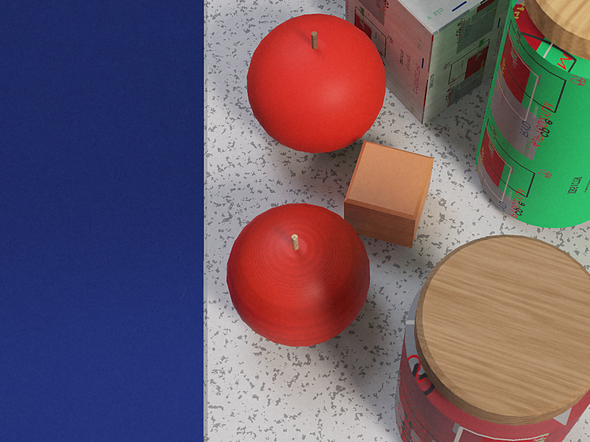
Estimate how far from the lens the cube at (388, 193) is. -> 477 mm.
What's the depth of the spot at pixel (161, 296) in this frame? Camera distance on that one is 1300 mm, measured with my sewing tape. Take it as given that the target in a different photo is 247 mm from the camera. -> 1300 mm.
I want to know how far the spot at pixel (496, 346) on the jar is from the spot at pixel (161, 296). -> 966 mm.
